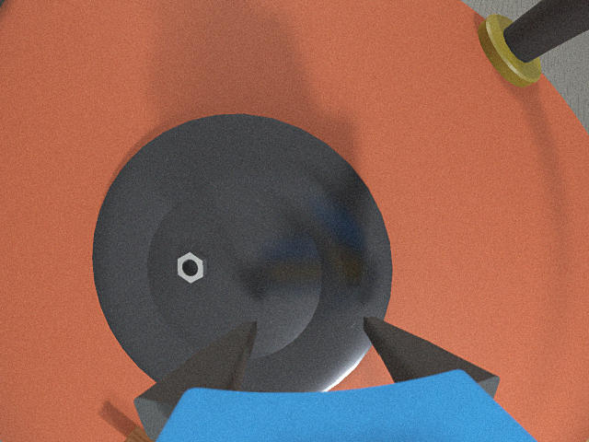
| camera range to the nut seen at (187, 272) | 0.18 m |
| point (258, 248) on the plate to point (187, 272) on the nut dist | 0.055 m |
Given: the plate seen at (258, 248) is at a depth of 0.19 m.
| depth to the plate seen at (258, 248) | 0.19 m |
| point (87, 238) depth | 0.189 m |
